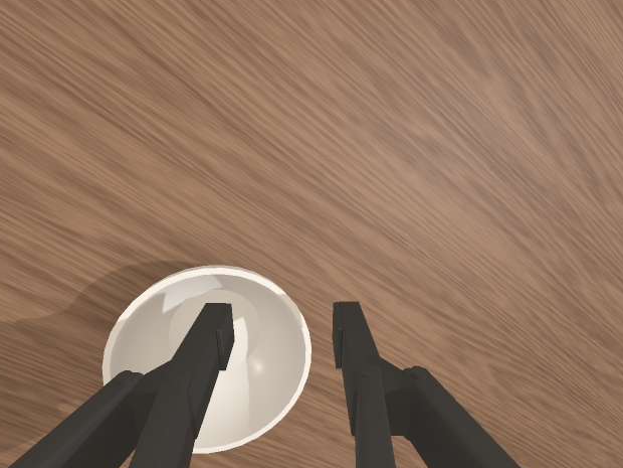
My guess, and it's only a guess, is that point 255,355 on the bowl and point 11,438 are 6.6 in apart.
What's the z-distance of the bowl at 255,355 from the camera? 8.1 in
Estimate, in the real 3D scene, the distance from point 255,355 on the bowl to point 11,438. 5.4 in
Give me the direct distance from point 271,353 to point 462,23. 9 in
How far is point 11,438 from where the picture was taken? 7.3 in
